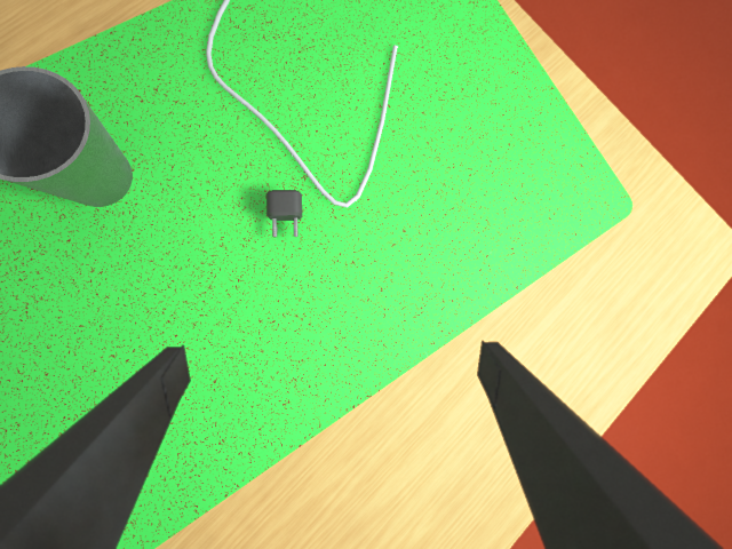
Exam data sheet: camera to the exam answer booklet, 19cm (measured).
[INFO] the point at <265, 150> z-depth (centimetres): 40
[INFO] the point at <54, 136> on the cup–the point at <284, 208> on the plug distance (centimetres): 19
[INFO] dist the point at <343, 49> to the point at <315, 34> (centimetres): 3
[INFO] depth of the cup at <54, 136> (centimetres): 34
